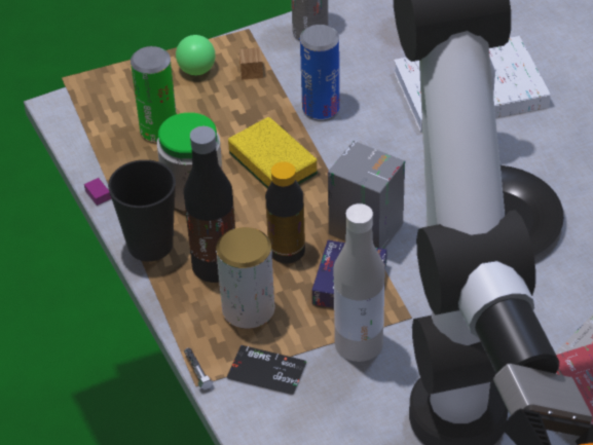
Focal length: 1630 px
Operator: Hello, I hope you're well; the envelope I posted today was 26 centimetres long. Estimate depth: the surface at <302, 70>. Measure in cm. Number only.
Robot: 223
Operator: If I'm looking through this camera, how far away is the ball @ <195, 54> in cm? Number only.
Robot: 231
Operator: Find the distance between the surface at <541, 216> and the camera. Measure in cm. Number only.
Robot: 214
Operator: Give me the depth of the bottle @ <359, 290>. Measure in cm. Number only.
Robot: 189
